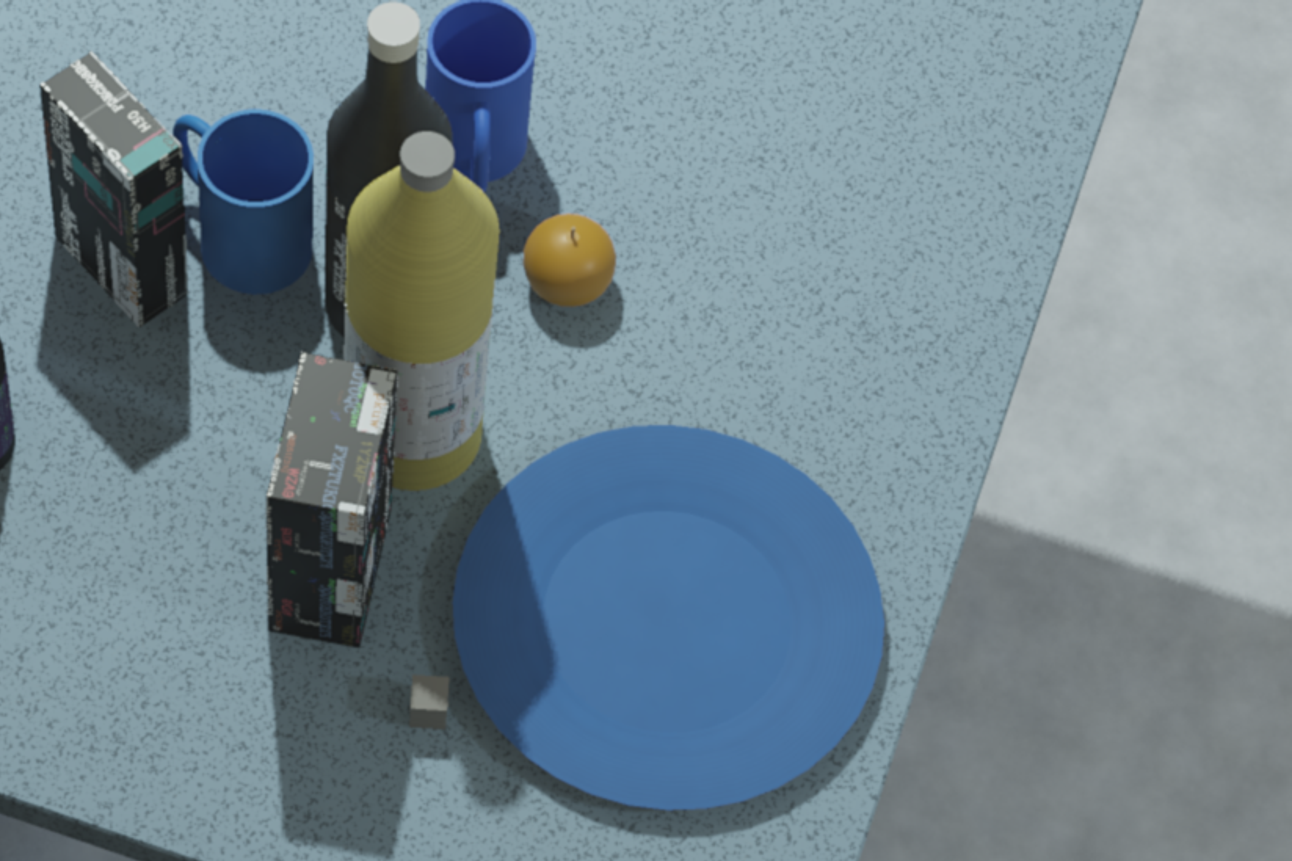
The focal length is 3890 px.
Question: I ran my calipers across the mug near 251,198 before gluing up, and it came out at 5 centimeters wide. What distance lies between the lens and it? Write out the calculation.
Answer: Actual size = 5.0 cm (your figure)
Endpoints: (199, 206), (312, 197)
Size in pixels = sqrt((312 - 199)^2 + (206 - 197)^2) = 113 px
Distance from the camera = focal length * actual size / size in pixels = 3890 * 5.0 / 113 = 172.1 cm
